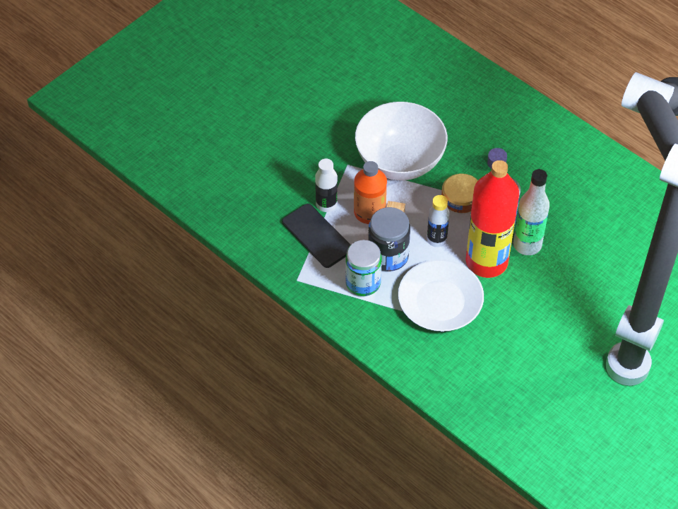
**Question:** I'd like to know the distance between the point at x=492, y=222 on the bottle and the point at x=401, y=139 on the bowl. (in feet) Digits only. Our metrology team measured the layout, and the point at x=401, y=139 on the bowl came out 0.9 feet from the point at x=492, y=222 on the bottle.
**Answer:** 0.9

